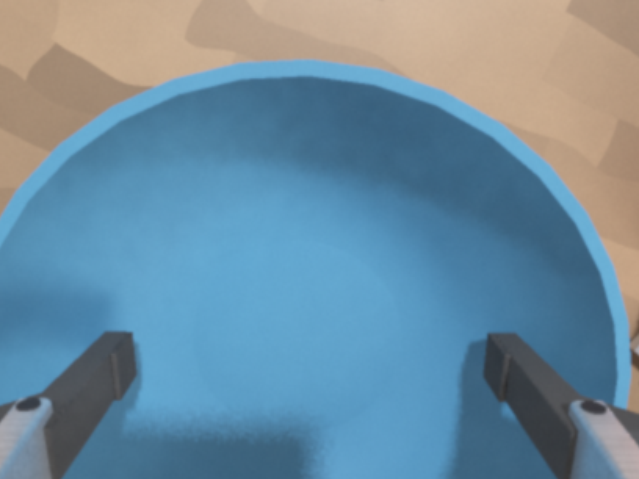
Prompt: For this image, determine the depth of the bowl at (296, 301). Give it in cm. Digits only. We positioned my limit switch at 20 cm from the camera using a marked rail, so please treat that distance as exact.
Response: 16.8

